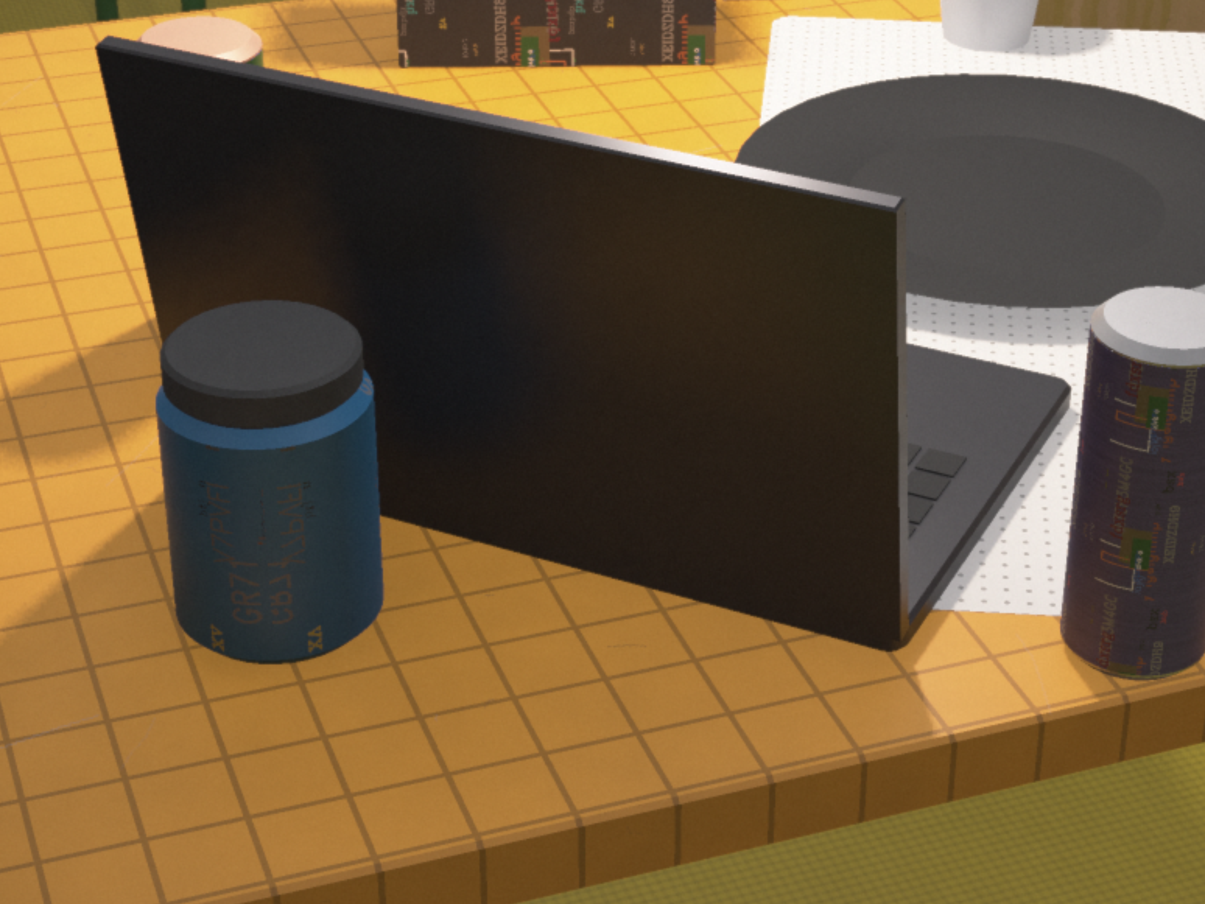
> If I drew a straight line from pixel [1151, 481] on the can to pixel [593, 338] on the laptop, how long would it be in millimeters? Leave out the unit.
197
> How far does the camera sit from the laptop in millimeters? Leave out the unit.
917
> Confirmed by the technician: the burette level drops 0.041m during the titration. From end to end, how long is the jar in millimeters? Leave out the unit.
128
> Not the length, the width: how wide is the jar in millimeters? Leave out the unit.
73
